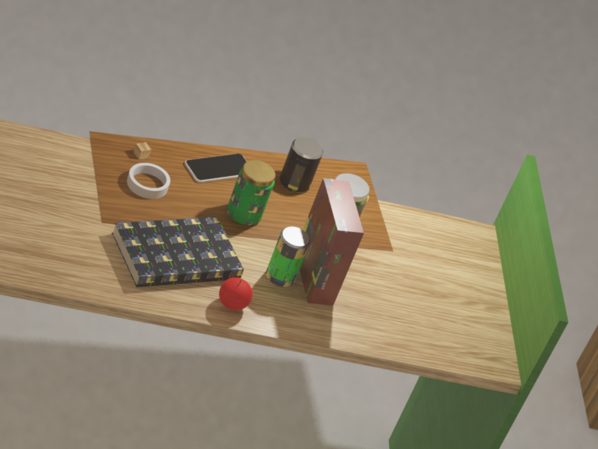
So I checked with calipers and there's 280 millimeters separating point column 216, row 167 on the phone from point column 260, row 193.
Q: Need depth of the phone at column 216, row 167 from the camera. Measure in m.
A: 5.36
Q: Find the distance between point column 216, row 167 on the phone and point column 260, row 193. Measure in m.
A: 0.28
